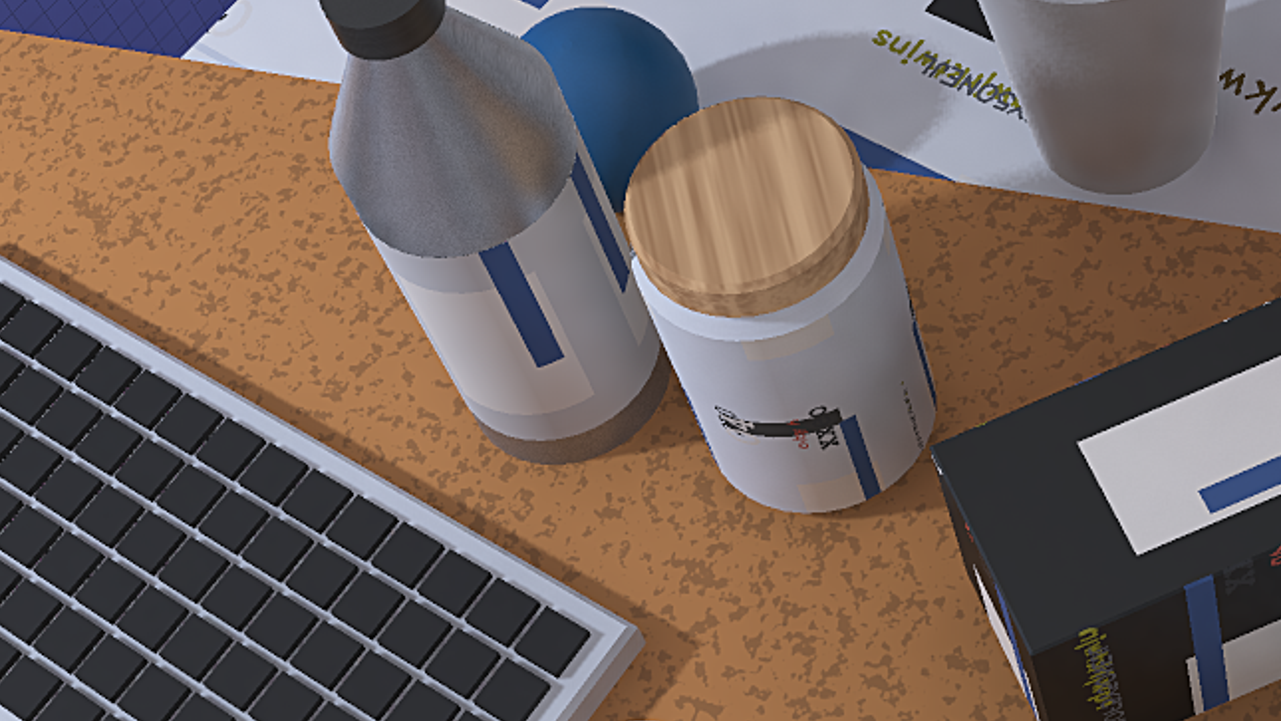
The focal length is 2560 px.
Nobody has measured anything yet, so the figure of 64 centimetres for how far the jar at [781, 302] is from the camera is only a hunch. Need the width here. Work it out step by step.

Depth ≈ 69.5 cm
Edges: (664, 345), (901, 265)
Apparent size = √((901 - 664)² + (345 - 265)²) = 250 px
Physical size = depth × apparent size / focal length = 69.5 × 250 / 2560 = 6.8 cm
